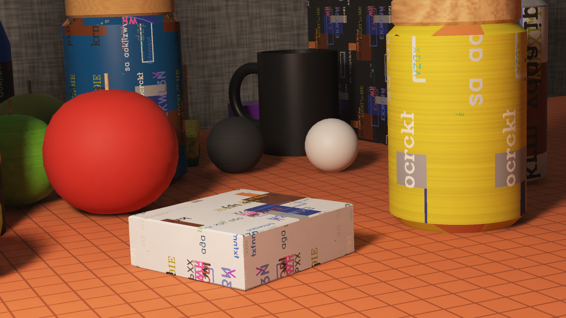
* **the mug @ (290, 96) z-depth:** 80.7 centimetres.
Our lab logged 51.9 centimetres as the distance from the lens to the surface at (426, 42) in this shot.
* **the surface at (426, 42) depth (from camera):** 51.9 centimetres.
